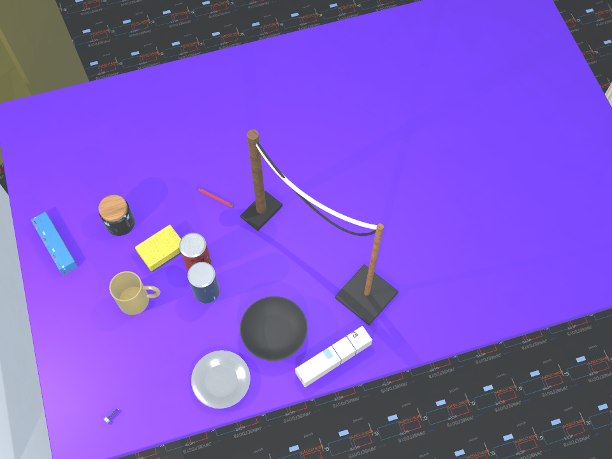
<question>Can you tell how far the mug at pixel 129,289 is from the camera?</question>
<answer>The mug at pixel 129,289 sits about 202 centimetres away.</answer>
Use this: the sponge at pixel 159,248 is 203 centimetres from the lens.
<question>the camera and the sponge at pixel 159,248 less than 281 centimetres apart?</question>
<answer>yes</answer>
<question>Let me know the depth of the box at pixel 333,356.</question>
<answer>191 centimetres from the camera.</answer>
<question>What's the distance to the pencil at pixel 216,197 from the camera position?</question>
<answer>It's 212 centimetres away.</answer>
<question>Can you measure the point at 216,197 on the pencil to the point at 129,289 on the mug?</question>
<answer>Straight line: 33 centimetres.</answer>
